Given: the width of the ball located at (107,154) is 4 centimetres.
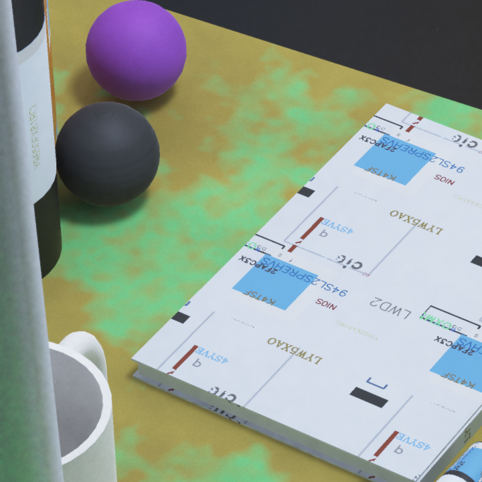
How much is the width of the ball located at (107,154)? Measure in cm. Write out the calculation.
Physical size = 4.0 cm (given)
No estimate is needed, so the answer is 4.0 cm.
